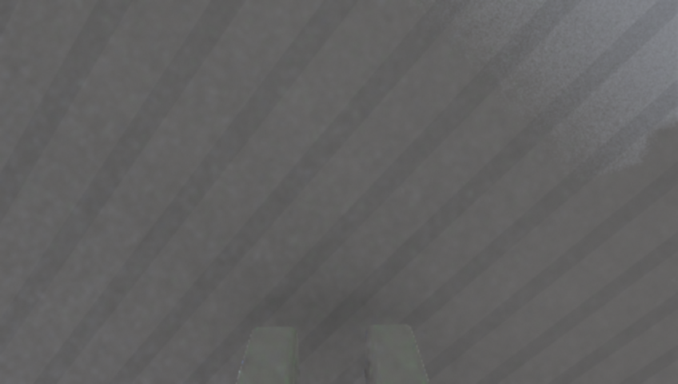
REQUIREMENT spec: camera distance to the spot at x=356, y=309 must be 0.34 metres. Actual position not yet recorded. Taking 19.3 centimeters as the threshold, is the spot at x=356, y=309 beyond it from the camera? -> no
